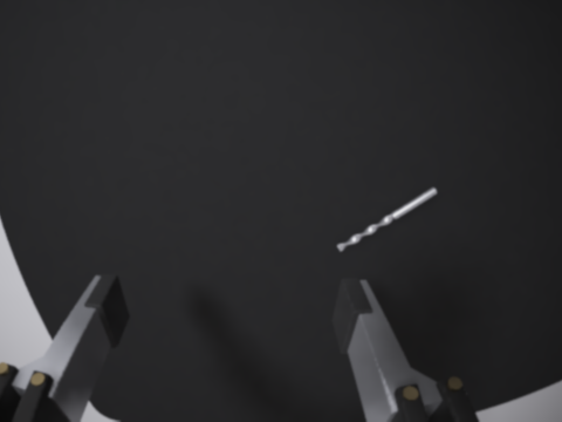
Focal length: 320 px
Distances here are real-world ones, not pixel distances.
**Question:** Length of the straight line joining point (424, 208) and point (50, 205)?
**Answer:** approx 21.5 centimeters

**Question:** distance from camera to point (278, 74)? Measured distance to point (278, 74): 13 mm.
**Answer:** That 13 mm doesn't fit this picture. I'd estimate 13.3 centimeters.

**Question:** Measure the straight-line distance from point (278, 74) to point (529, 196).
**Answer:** Somewhere around 15.2 centimeters.

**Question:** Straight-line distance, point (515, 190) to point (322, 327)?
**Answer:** 13.5 centimeters

